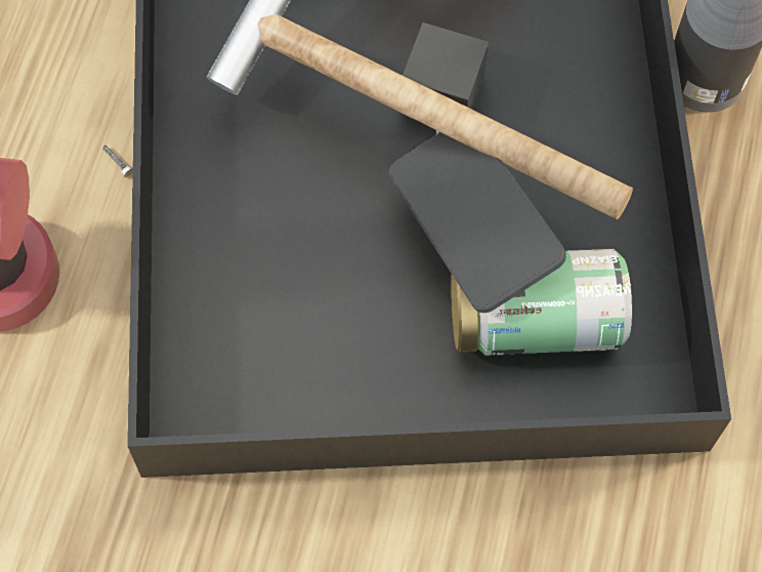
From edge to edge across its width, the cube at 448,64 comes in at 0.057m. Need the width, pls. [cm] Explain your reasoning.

Actual size ≈ 5.7 cm, as given
There's nothing to calculate: the width is 5.7 cm.
